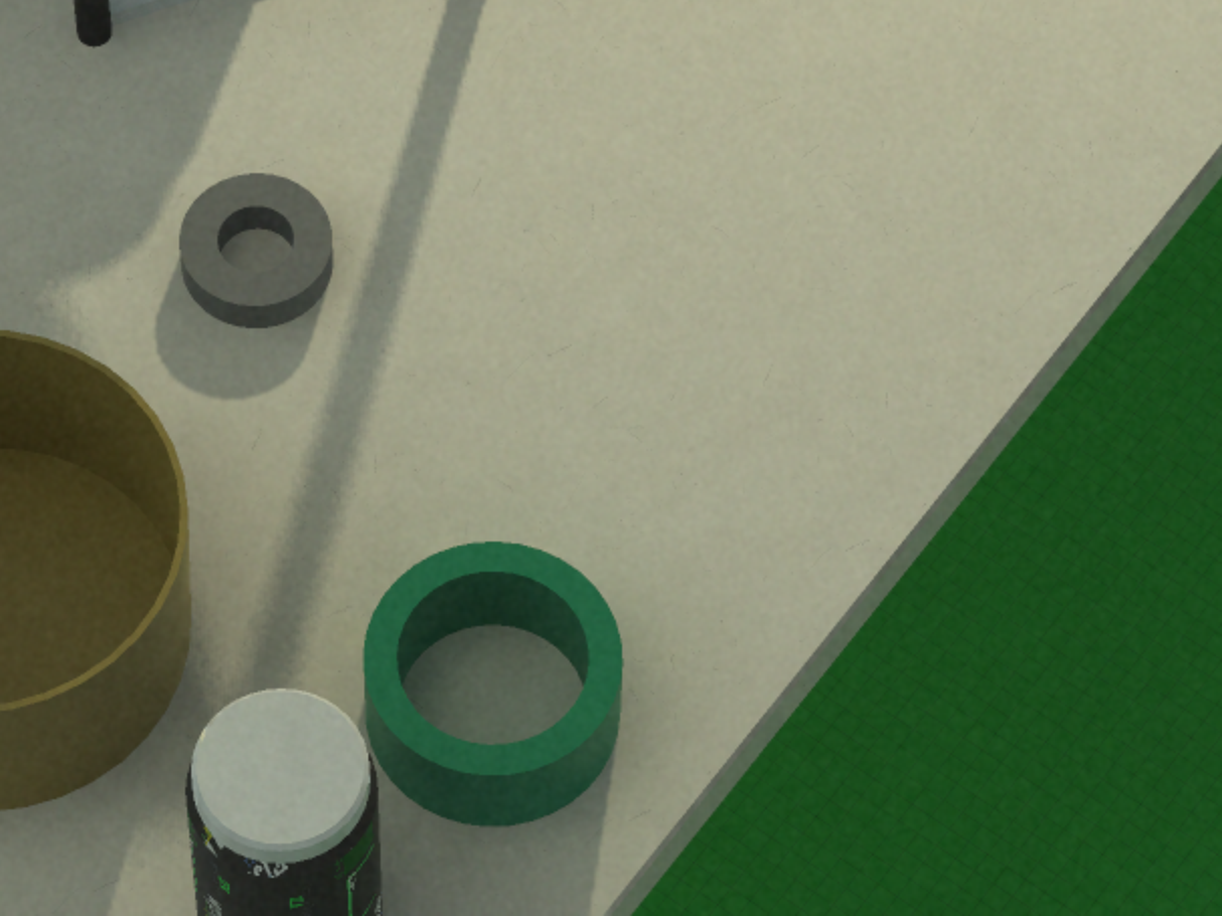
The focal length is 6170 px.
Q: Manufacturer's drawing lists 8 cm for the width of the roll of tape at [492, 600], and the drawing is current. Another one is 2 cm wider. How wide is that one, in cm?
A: 10
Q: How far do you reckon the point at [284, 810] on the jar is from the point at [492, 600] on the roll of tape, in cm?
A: 17
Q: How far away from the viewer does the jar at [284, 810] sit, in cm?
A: 182
